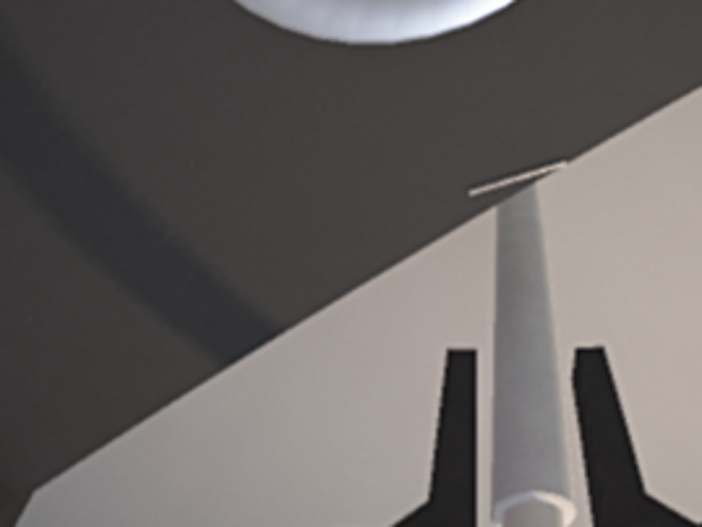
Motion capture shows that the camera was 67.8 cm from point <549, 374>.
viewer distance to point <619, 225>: 120.2 cm
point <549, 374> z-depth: 67.8 cm
